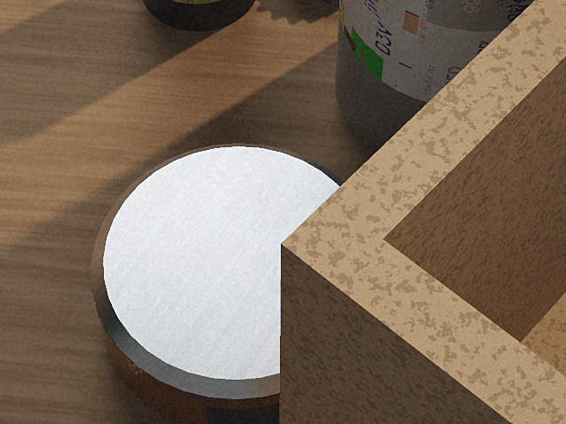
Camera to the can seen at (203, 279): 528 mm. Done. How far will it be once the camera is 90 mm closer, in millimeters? 438 mm
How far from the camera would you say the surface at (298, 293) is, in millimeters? 341 mm
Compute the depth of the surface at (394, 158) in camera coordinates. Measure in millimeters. 341 mm
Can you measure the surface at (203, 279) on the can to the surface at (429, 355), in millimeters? 224 mm
